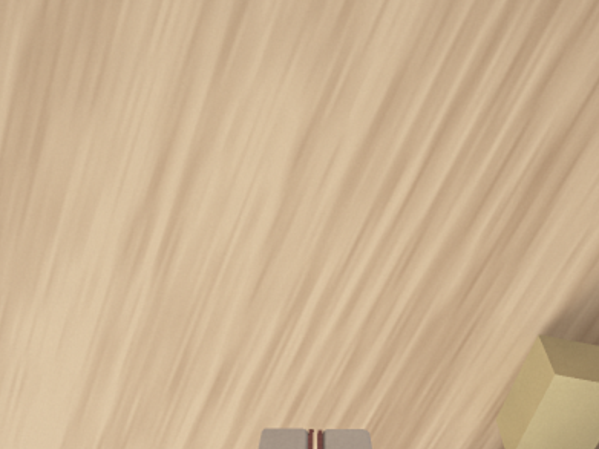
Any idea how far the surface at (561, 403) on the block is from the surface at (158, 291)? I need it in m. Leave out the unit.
0.129

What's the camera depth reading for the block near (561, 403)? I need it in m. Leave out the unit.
0.254

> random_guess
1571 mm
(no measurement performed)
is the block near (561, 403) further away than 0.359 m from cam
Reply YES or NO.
NO

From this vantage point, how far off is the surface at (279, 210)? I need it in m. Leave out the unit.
0.241

